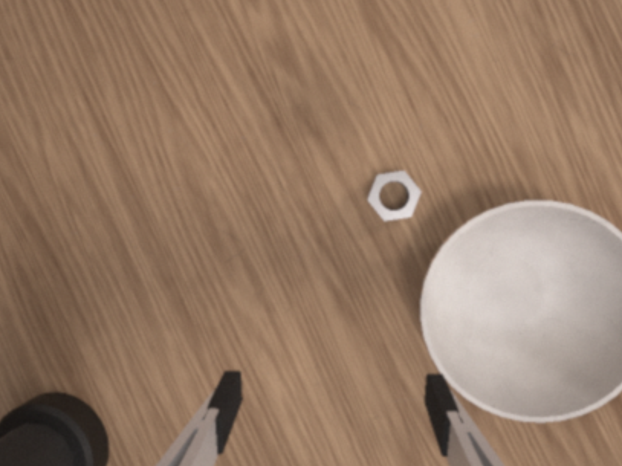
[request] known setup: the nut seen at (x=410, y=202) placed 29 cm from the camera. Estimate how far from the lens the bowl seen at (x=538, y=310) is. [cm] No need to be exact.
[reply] 30 cm from the camera.
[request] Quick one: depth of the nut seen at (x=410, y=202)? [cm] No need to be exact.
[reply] It's 29 cm away.
